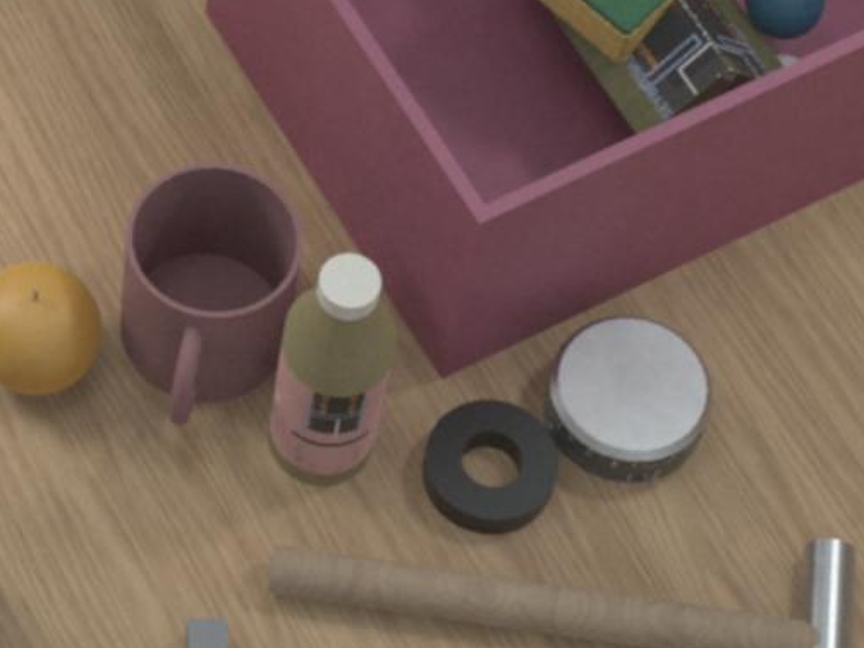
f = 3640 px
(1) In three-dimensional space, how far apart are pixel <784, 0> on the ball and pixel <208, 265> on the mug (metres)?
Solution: Approximately 0.34 meters.
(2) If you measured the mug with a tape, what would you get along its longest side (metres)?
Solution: Approximately 0.13 meters.
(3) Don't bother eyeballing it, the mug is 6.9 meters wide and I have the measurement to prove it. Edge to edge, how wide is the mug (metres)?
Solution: That 6.9 meters doesn't fit this picture. I'd estimate 0.09 meters.
